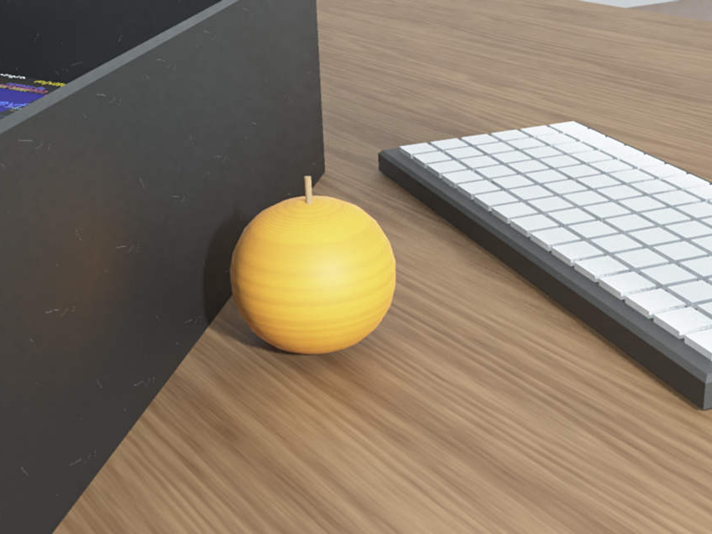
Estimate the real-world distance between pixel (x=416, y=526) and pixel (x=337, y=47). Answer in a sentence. The Euclidean distance from pixel (x=416, y=526) to pixel (x=337, y=47) measures 0.701 meters.
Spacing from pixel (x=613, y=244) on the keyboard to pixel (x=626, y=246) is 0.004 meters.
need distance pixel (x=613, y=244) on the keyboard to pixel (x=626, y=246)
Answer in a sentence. Pixel (x=613, y=244) on the keyboard and pixel (x=626, y=246) are 0.004 meters apart.
